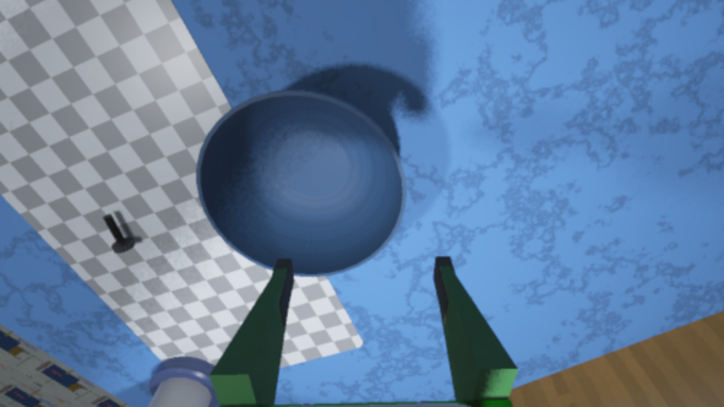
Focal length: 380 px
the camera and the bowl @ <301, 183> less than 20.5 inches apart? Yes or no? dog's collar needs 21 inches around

yes

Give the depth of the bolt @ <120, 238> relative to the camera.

14.6 inches

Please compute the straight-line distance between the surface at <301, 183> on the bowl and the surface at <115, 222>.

7.3 inches

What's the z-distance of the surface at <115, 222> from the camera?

14.4 inches

